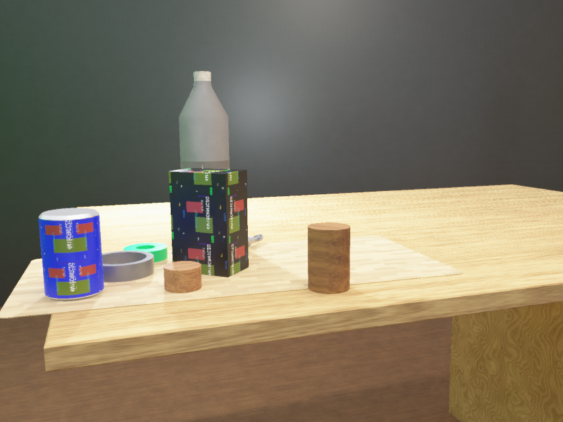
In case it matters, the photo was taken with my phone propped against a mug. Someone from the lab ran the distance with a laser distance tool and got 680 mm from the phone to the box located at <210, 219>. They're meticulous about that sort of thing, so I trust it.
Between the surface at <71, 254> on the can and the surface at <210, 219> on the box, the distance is 165 mm.
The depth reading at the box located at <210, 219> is 680 mm.
